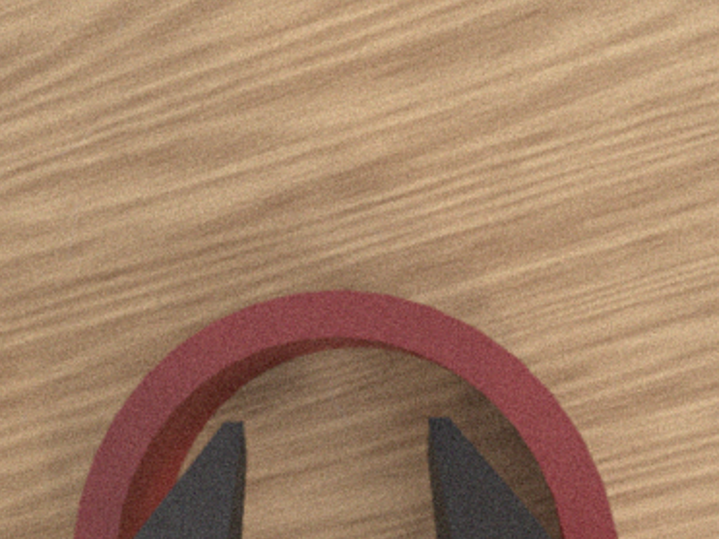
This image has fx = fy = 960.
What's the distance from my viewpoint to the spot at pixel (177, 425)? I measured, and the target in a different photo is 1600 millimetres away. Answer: 174 millimetres
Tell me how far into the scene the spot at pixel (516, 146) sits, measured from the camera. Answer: 188 millimetres
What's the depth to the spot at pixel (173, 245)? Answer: 197 millimetres
